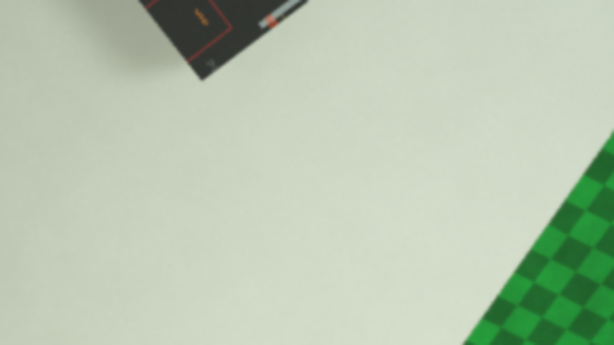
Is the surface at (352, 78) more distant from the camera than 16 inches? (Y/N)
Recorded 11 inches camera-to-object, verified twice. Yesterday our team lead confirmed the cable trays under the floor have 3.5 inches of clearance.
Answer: N
